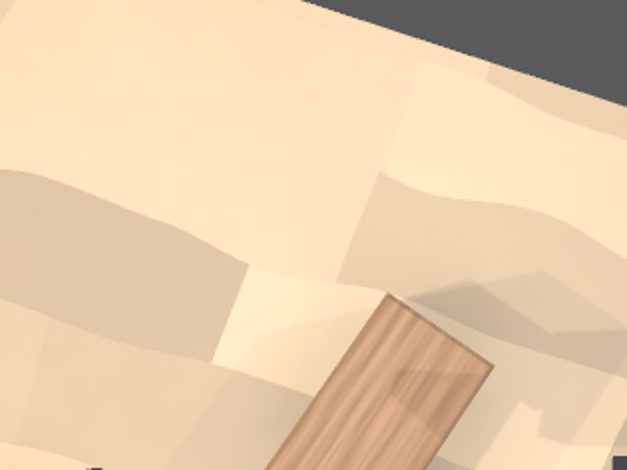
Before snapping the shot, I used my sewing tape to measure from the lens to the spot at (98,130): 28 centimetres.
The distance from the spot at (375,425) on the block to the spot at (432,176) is 11 centimetres.
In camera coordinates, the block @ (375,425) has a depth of 20 centimetres.
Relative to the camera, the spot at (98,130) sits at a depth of 28 centimetres.
